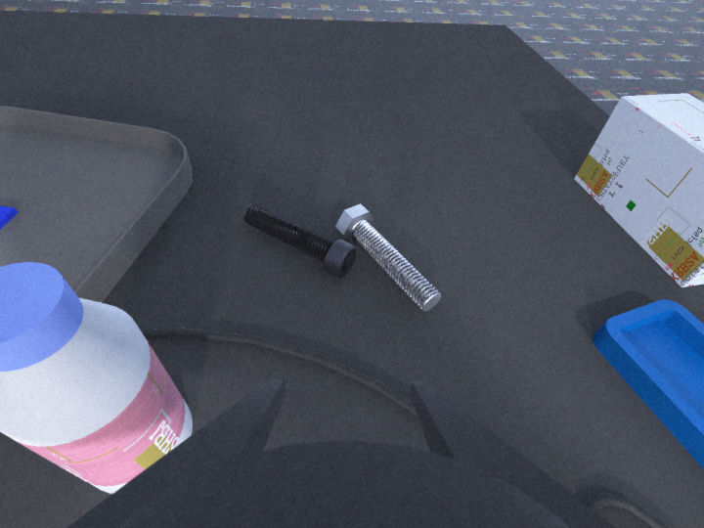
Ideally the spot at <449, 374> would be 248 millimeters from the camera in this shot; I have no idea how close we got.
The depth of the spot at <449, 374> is 226 millimeters.
